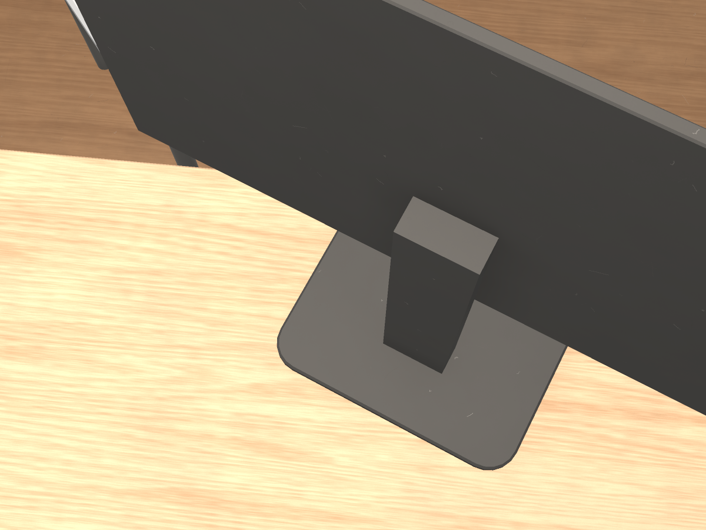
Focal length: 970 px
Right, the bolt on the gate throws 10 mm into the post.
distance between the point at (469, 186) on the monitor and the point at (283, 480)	367 mm
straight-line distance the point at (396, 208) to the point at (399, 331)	174 mm
